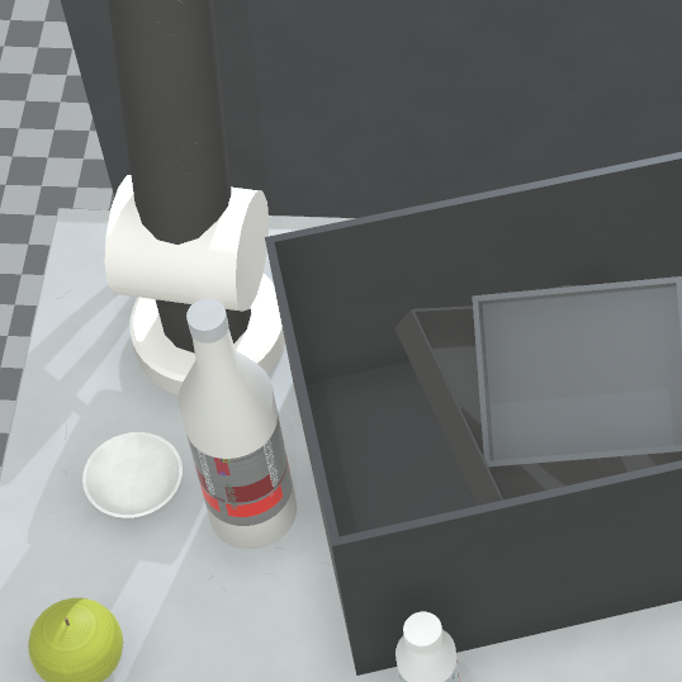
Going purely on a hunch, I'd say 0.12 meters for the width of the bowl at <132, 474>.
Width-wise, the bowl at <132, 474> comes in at 0.09 meters.
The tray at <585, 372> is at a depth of 1.97 meters.
